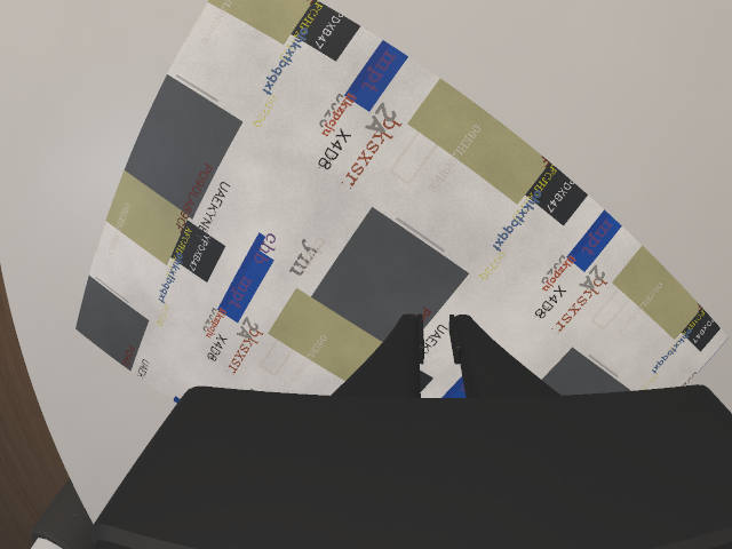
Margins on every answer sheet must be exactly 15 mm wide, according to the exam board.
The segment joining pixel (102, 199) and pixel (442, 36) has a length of 169 mm.
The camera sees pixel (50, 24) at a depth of 155 mm.
